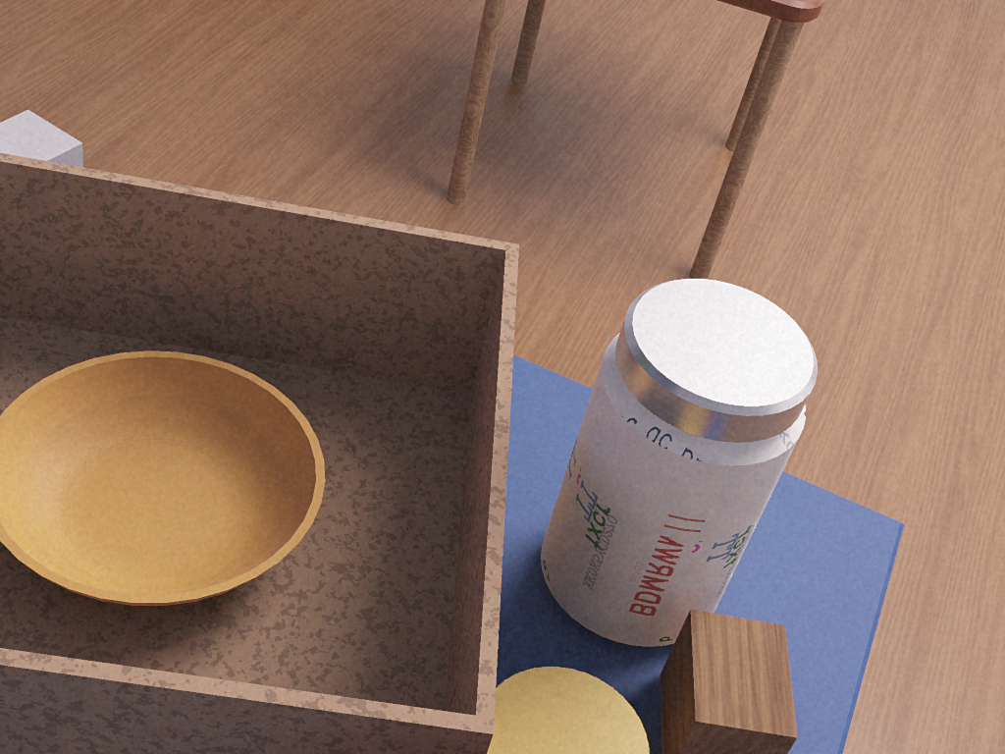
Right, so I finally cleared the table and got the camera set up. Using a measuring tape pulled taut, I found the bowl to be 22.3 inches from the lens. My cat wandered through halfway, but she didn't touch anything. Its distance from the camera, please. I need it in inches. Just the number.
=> 22.3
